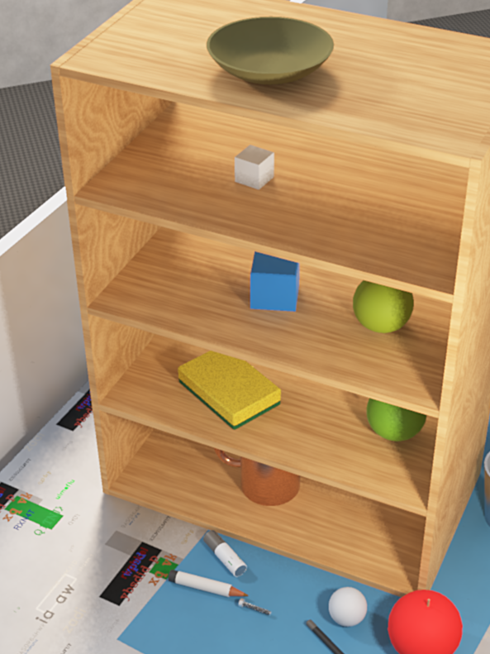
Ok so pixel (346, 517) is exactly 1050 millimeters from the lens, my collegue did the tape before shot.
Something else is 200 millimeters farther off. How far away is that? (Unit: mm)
1250 millimeters
